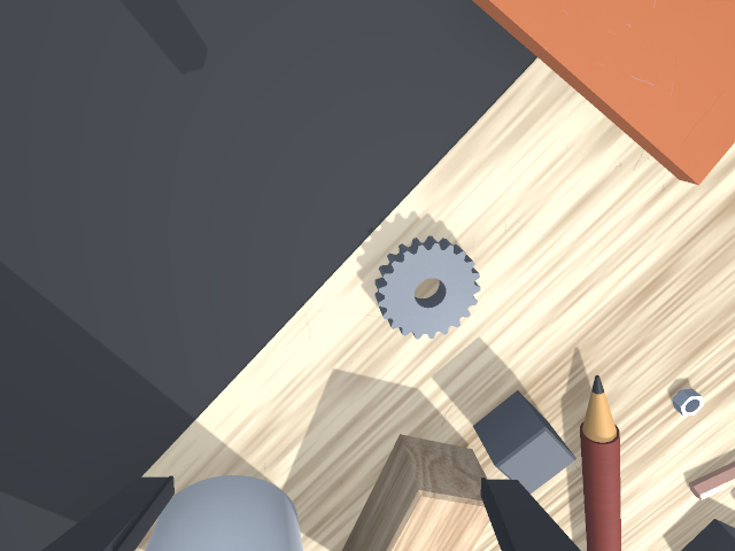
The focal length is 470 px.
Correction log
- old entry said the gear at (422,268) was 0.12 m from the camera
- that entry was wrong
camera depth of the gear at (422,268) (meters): 0.15
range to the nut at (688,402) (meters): 0.2
